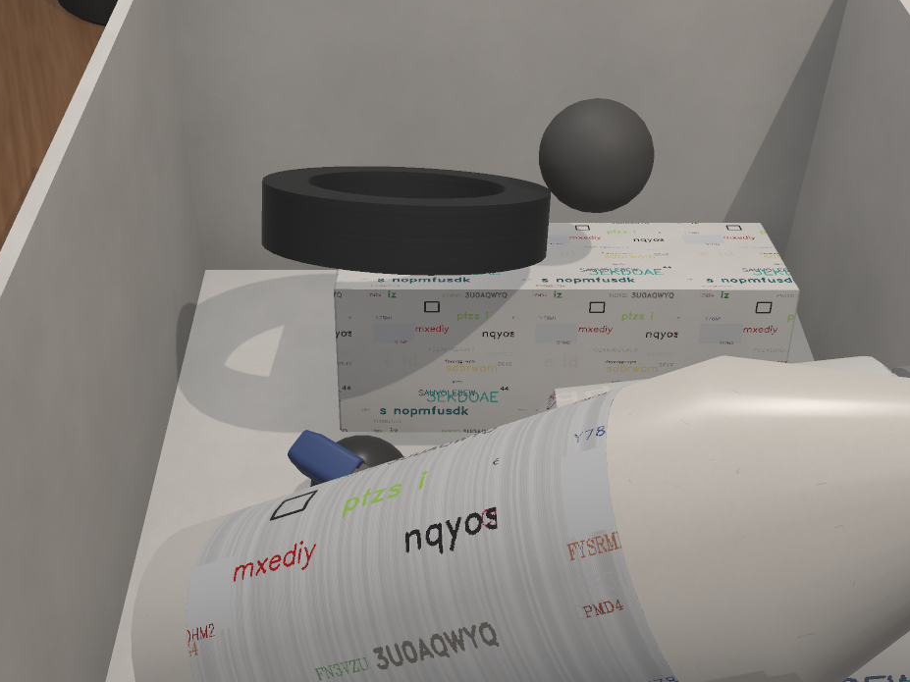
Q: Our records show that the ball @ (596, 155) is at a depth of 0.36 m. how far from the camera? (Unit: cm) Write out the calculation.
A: Depth = 36.0 cm (given)
So the depth is 36.0 cm.
